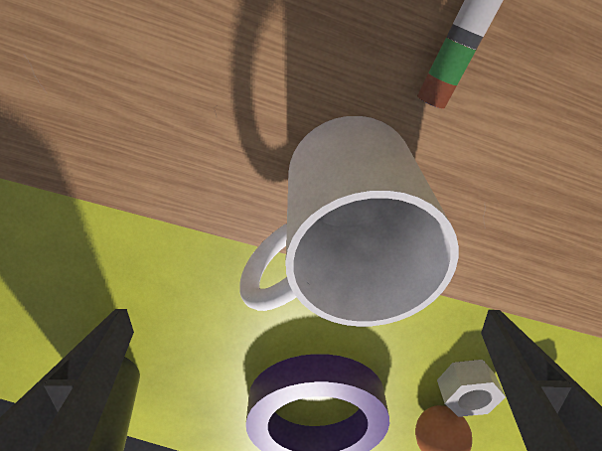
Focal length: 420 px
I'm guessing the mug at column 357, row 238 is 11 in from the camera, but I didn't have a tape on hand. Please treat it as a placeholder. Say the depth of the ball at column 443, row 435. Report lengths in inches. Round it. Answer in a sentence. The distance from the camera to the ball at column 443, row 435 is 12 in.
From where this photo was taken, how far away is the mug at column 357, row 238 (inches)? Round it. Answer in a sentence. The distance between the lens and the mug at column 357, row 238 is 9 in.
